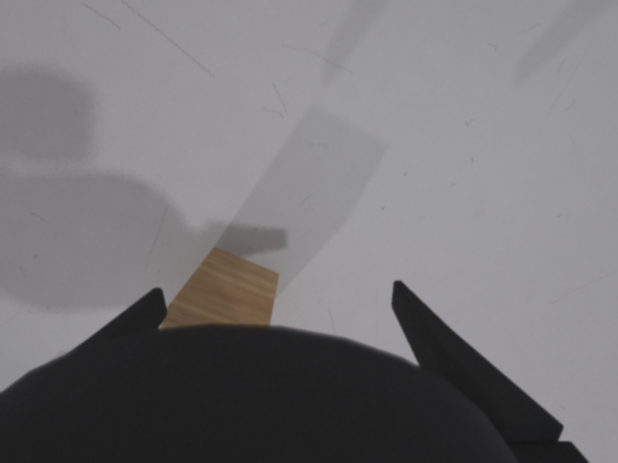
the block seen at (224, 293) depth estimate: 0.137 meters.
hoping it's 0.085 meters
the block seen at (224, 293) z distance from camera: 0.137 meters.
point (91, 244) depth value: 0.171 meters.
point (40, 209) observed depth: 0.163 meters.
